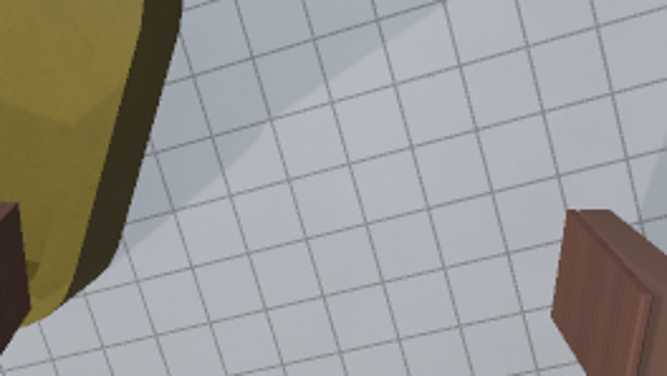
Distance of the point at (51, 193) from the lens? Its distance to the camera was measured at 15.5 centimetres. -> 15.5 centimetres.
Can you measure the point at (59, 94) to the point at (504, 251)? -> 9.4 centimetres.
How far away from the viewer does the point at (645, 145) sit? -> 14.5 centimetres.
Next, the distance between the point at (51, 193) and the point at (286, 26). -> 5.9 centimetres.
